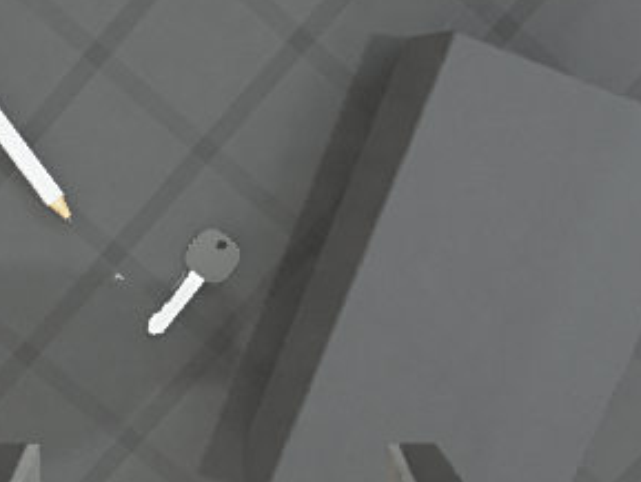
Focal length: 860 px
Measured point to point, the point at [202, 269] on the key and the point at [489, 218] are 11 cm apart.
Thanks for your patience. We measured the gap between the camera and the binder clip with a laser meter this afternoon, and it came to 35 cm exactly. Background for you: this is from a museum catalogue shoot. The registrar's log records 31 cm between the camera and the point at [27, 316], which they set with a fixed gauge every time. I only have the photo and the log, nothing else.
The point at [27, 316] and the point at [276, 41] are 14 cm apart.
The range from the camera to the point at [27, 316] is 31 cm.
